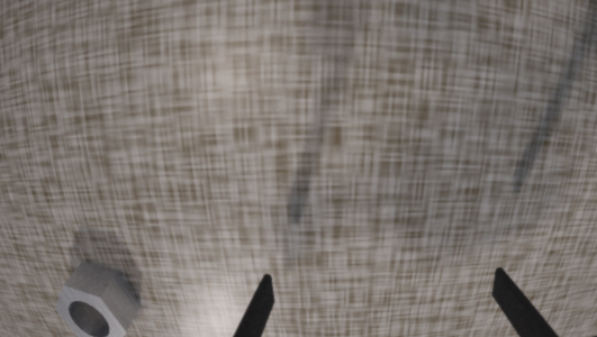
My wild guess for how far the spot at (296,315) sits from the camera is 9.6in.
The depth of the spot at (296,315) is 6.5in.
